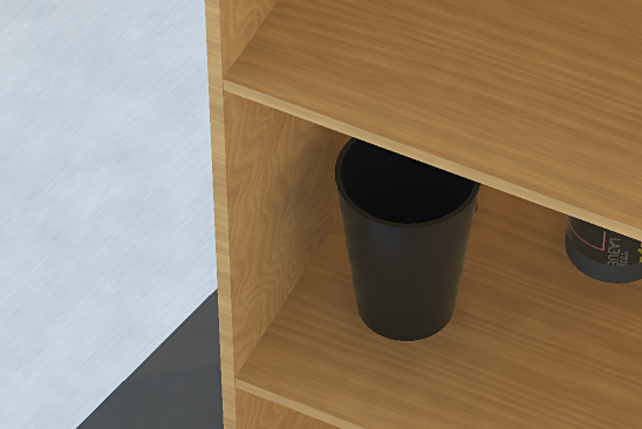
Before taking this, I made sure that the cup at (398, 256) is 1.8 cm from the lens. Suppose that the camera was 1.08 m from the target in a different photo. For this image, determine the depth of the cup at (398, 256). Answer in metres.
It looks closer to 1.83 m, so I'd double-check that 1.8 cm.
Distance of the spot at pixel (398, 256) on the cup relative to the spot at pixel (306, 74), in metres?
0.16 m
